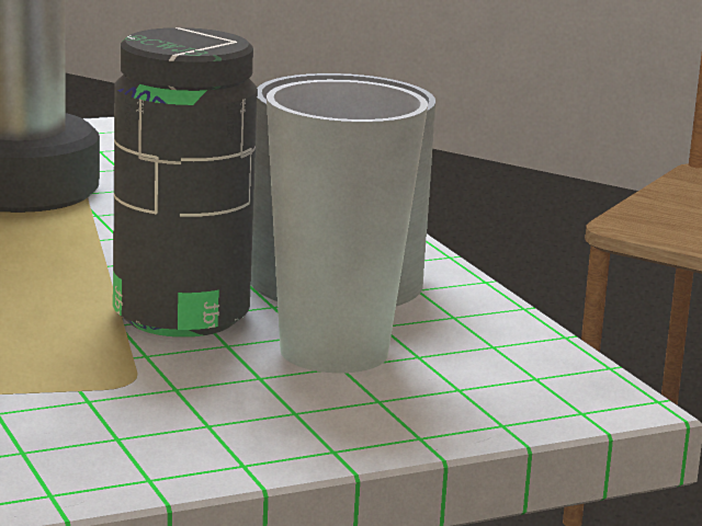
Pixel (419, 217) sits 86.5 cm from the camera.
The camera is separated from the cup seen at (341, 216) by 75.9 cm.
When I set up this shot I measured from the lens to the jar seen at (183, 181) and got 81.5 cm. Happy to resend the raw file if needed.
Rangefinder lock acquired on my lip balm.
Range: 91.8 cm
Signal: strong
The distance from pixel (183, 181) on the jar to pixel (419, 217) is 13.5 cm.
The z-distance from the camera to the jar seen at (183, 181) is 81.5 cm.
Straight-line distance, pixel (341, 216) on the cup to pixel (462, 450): 11.4 cm.
